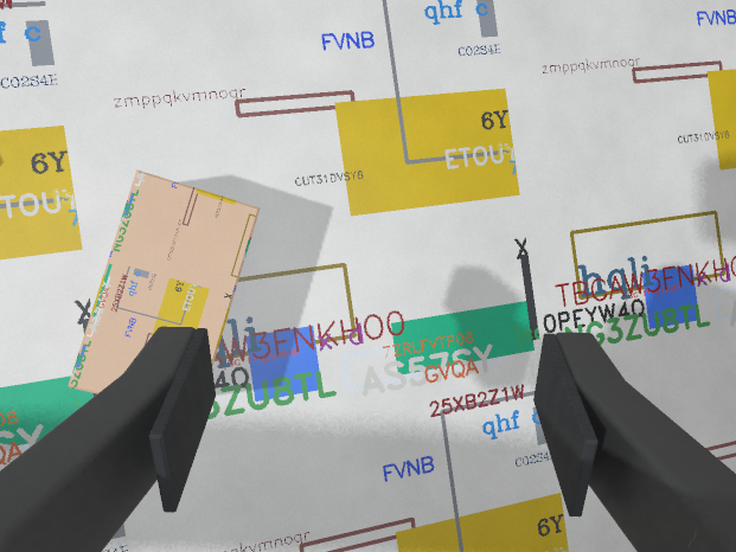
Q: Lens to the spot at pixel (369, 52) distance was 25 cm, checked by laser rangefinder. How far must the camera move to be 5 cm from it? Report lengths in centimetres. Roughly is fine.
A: 20 cm
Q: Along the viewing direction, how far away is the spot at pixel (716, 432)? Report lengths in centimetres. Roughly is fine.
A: 28 cm
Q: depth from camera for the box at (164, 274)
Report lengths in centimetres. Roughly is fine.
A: 20 cm
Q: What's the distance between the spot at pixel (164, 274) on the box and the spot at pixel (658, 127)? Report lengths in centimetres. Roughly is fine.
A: 21 cm
